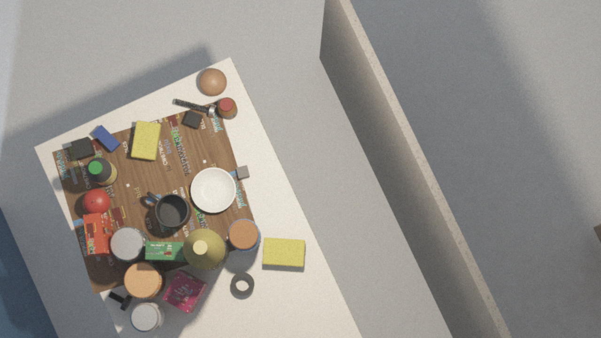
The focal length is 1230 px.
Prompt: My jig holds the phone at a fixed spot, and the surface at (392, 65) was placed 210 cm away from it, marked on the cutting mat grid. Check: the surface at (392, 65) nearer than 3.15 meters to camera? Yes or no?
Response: yes

